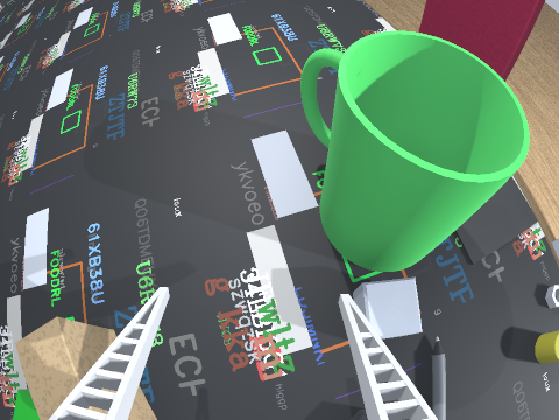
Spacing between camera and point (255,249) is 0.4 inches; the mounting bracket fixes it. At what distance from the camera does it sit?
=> I think there's been a mix-up: it looks like 7.9 inches, not 0.4 inches.
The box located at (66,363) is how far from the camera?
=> about 4.4 inches
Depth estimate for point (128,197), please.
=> about 8.7 inches
